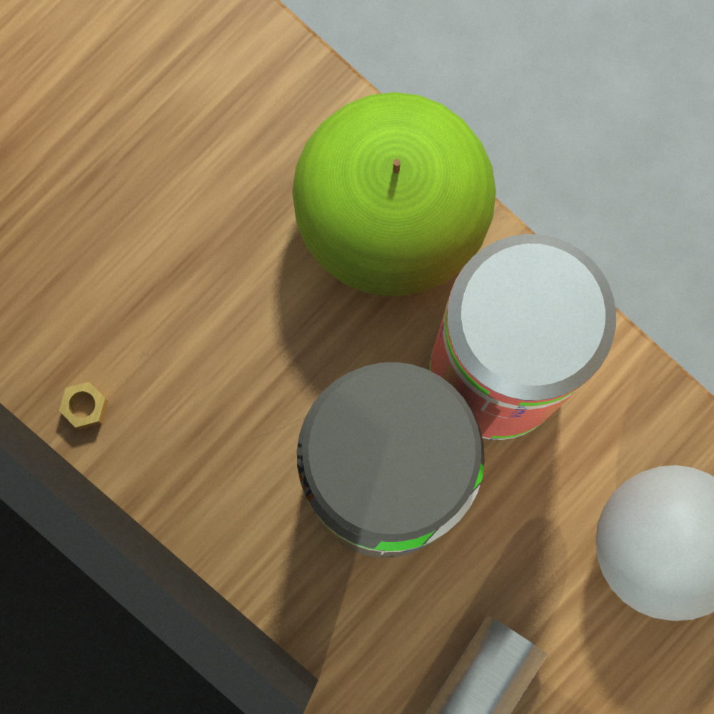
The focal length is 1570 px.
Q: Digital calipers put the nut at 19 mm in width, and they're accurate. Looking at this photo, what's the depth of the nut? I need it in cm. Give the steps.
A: Real size ≈ 1.9 cm (as stated)
Opposite edges: (65, 388), (100, 423)
Size in pixels = √((100 − 65)² + (423 − 388)²) = 49 px
Distance from the camera = focal length × real size ÷ size in pixels = 1570 × 1.9 ÷ 49 = 60.9 cm
